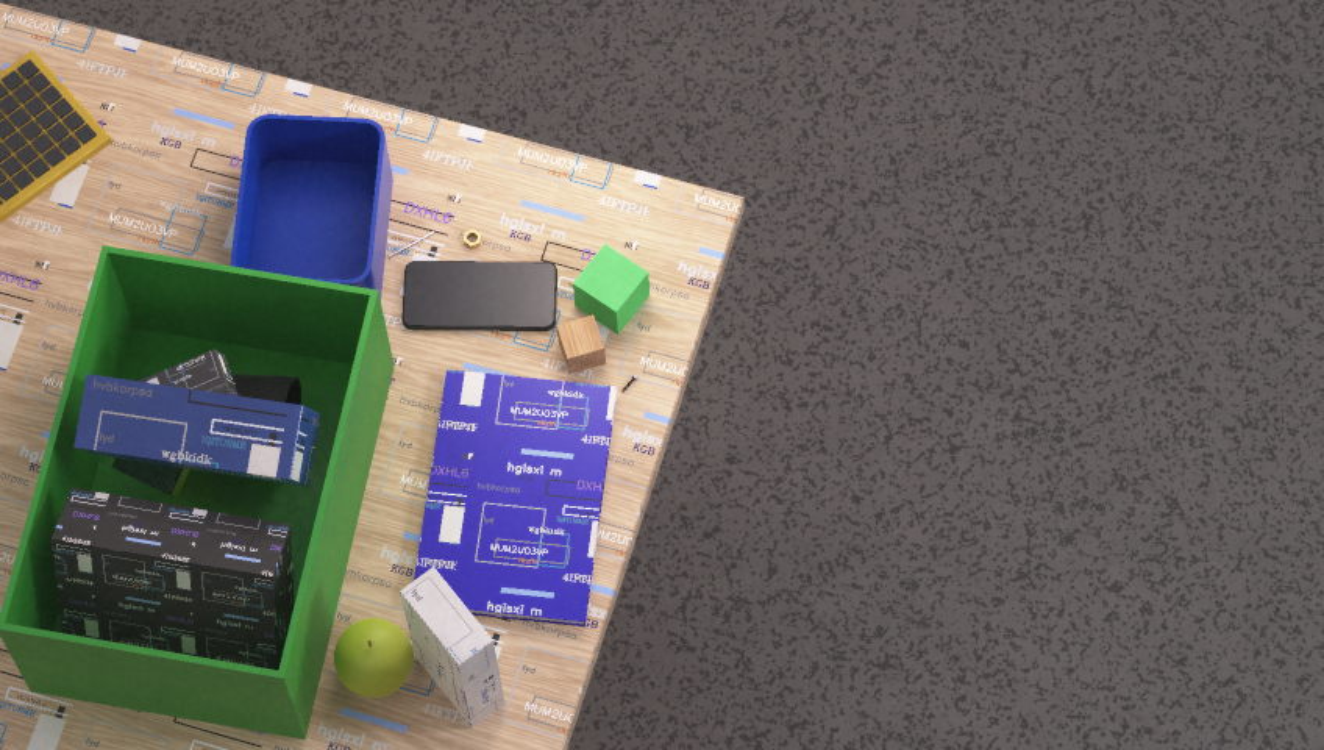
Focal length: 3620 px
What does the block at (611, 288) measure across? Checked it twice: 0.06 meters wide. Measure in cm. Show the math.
Actual span: about 6.0 cm (given)
There's nothing to calculate: the width is 6.0 cm.
